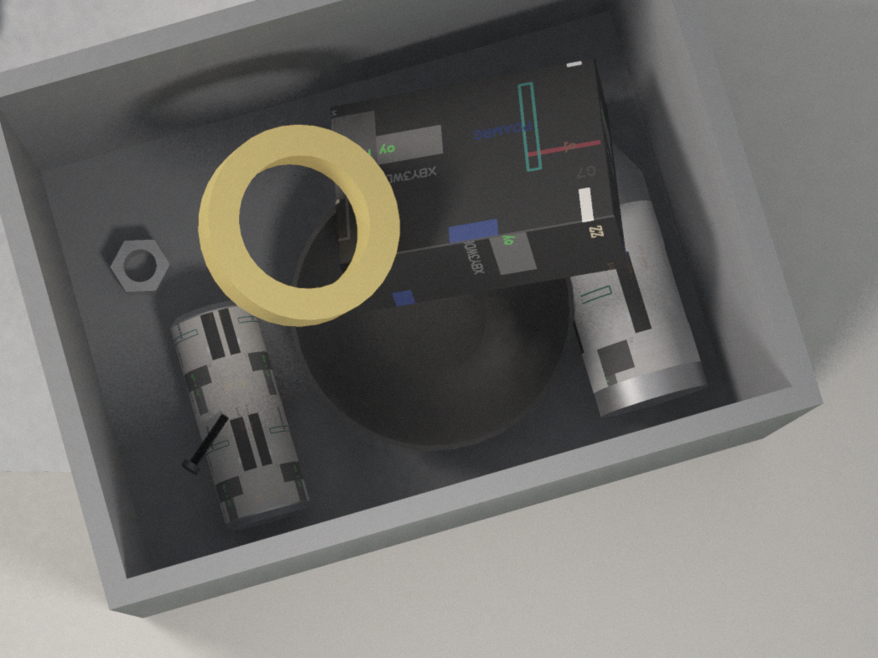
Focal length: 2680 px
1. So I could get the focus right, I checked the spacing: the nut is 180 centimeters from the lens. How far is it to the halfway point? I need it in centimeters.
90
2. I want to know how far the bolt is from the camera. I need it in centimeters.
174
